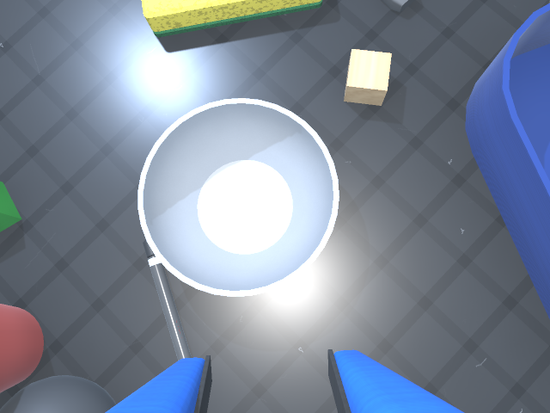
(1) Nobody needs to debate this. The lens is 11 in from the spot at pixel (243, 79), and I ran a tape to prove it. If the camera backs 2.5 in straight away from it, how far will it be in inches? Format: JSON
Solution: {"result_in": 13.5}
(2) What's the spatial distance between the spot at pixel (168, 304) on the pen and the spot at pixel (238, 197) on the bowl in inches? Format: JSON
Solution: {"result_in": 2.5}
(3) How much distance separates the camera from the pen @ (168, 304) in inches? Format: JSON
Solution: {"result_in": 10}
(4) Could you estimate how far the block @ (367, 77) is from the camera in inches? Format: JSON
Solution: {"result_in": 10}
